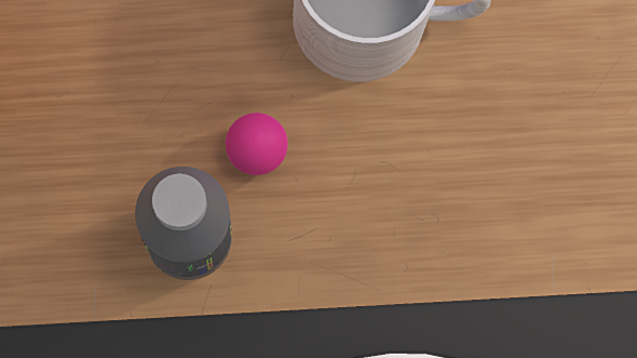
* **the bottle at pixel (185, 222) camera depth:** 0.82 m
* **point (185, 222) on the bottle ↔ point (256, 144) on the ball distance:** 0.112 m
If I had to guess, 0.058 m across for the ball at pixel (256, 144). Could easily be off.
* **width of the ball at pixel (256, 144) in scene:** 0.039 m
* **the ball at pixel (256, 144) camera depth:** 0.916 m
